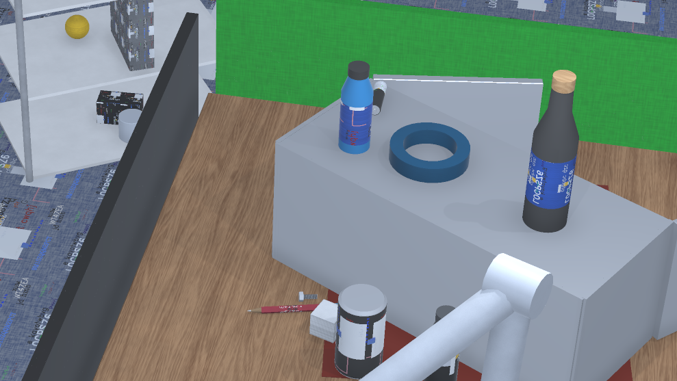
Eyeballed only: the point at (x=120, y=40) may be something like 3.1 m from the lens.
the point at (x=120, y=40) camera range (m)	4.2
